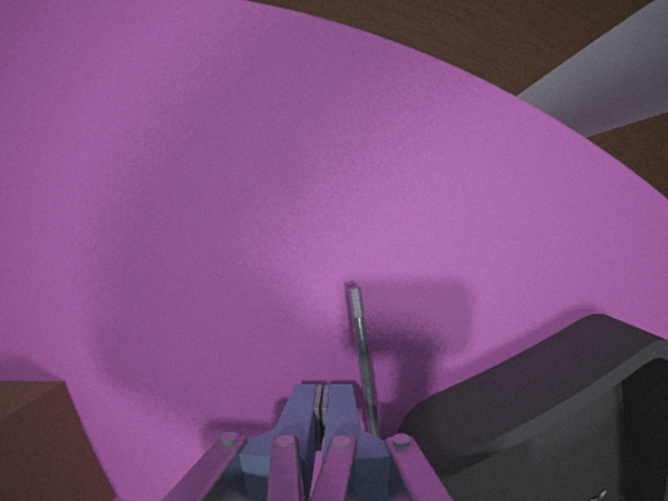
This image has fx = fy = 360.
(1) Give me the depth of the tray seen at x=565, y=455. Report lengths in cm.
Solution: 12.6 centimetres
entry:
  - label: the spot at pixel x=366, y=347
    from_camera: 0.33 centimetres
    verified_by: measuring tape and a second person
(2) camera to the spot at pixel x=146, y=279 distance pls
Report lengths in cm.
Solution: 13 centimetres
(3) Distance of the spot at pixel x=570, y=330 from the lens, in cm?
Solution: 12 centimetres
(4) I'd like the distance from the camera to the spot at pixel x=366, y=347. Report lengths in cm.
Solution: About 12 centimetres, going by the photo. Is 0.33 centimetres a typo?
